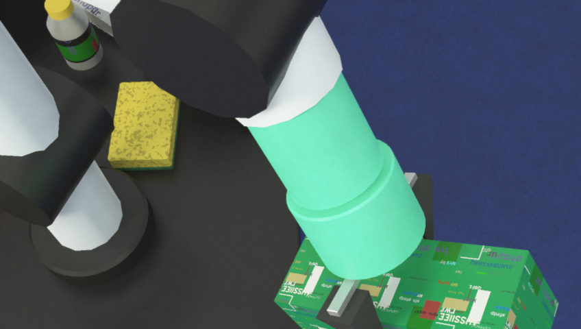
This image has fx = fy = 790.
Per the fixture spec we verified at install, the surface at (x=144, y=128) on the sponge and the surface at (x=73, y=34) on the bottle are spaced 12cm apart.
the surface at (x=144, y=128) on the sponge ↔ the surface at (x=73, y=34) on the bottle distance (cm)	12
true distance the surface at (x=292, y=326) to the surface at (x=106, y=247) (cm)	17.2
